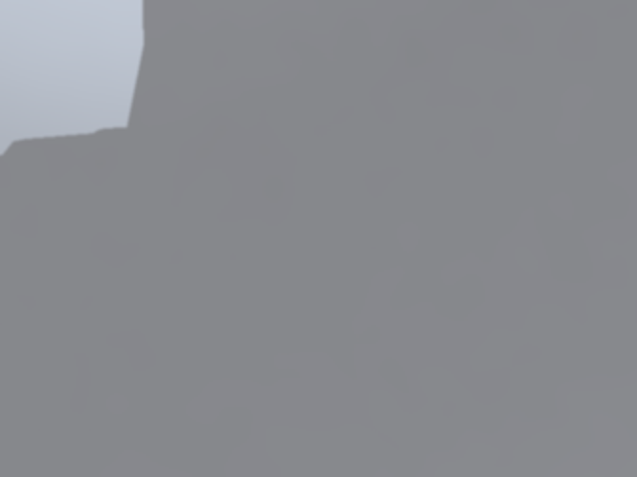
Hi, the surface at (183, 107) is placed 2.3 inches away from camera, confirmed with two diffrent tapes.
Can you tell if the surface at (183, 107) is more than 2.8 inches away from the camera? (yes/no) no
